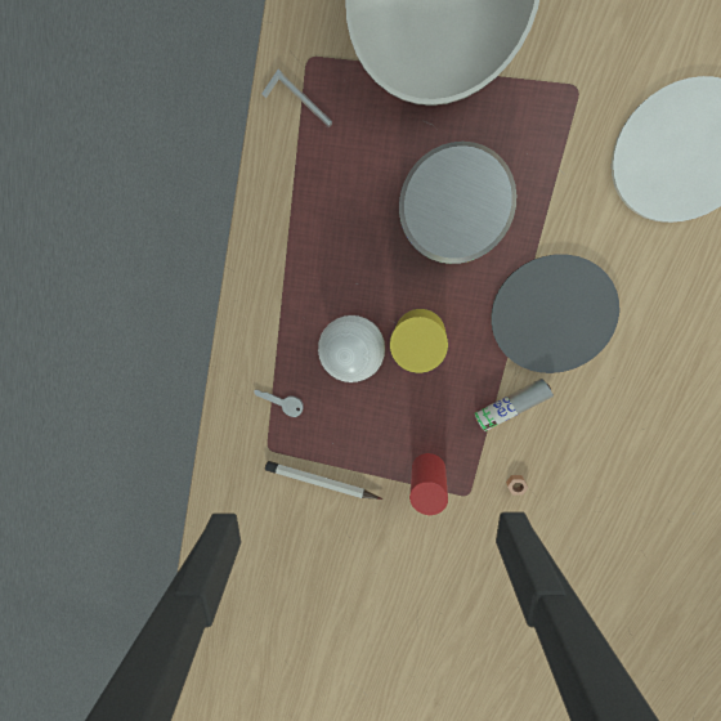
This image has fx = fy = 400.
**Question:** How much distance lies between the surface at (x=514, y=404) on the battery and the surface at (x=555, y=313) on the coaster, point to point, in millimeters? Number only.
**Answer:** 83

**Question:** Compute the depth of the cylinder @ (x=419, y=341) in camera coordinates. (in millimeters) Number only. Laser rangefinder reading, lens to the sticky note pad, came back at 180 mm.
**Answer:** 307

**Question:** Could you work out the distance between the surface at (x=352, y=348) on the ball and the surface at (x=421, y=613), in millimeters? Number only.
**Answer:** 320

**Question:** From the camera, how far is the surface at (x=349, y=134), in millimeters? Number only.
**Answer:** 322

